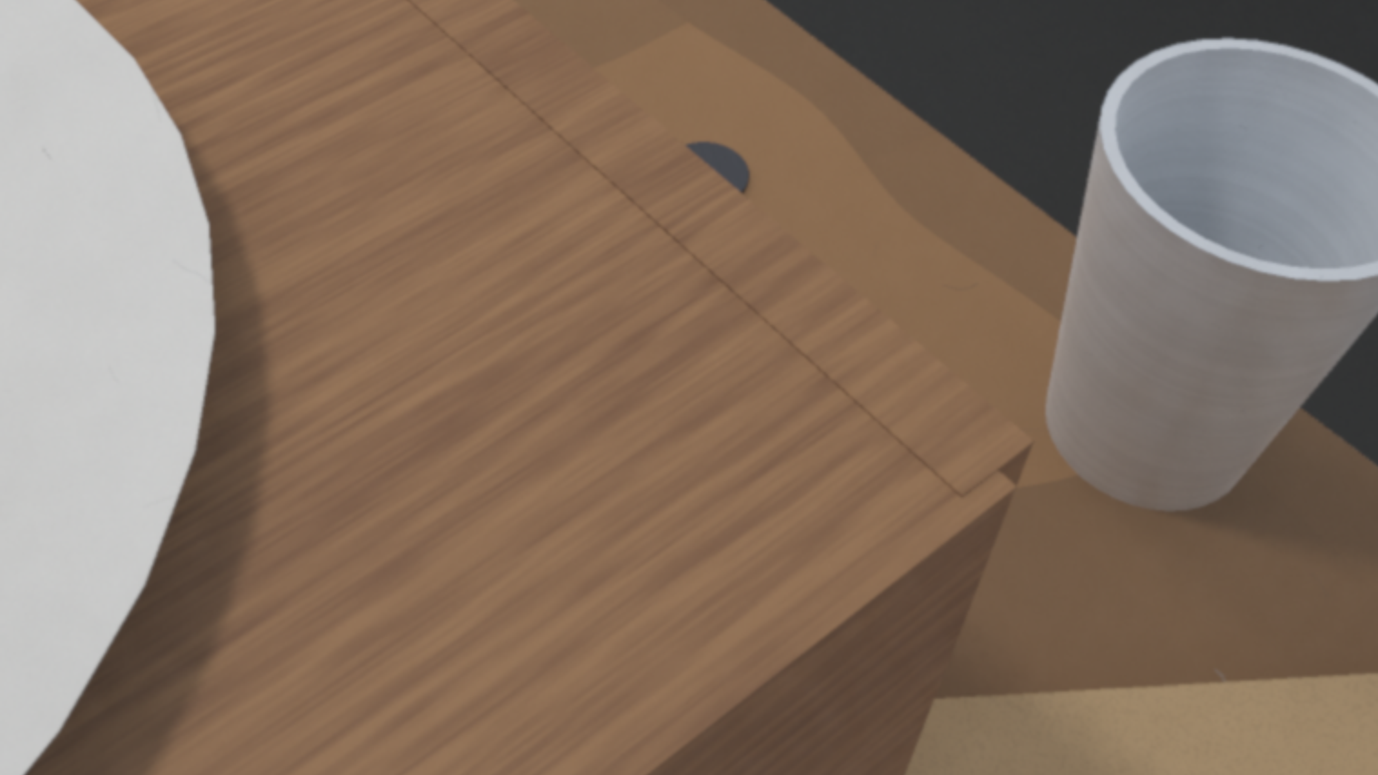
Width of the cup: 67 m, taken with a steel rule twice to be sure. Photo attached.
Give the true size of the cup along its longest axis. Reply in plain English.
Estimated 112 millimetres.
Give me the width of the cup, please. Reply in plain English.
67 m can't be right. It looks like about 67 millimetres.
